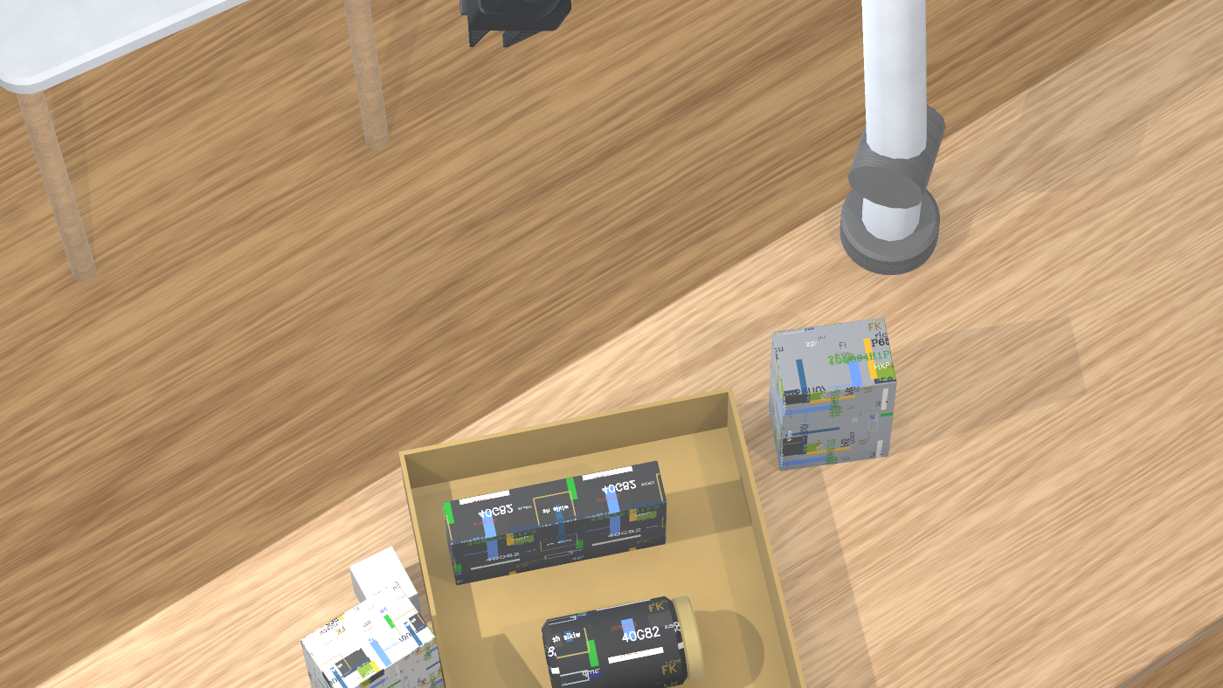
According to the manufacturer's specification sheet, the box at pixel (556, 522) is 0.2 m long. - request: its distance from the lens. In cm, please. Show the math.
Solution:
Actual size ≈ 20.0 cm, as given
Edges: (448, 544), (666, 501)
Size in the image = √((666 − 448)² + (544 − 501)²) = 222 px
Focal length ≈ 3770 px
Distance = focal length × actual size ÷ size in the image = 3770 × 20.0 ÷ 222 = 339.6 cm
